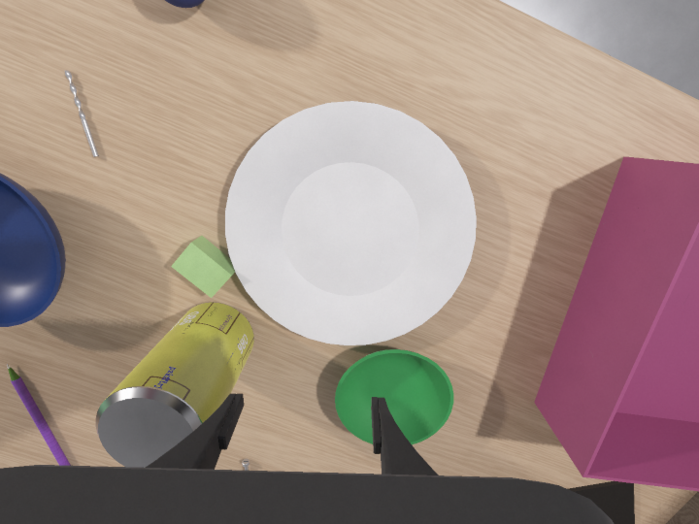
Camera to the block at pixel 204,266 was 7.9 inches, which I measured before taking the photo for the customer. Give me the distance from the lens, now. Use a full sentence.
The block at pixel 204,266 has a depth from the camera of 7.9 inches.
